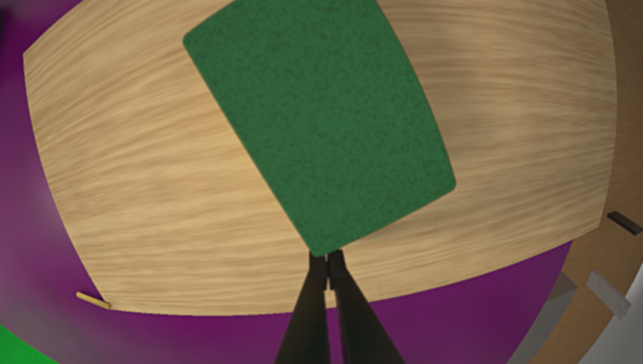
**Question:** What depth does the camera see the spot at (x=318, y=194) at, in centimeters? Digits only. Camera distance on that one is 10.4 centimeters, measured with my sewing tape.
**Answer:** 10.4

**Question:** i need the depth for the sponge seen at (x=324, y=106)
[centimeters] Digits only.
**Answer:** 9.3

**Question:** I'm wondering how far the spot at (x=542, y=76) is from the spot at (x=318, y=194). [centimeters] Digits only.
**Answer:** 18.8

